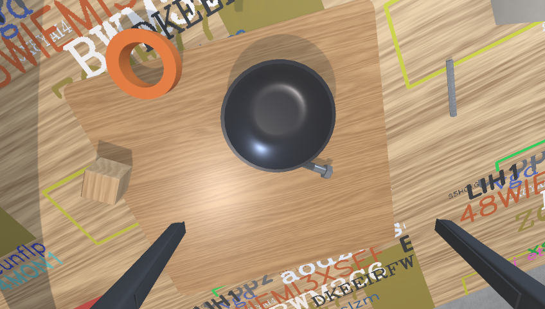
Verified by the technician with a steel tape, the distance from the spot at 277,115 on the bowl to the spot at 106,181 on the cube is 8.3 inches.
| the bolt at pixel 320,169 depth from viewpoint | 13.3 inches |
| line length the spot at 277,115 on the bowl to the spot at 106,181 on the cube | 8.3 inches |
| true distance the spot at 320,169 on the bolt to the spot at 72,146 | 12.1 inches |
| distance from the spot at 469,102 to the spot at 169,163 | 15.5 inches |
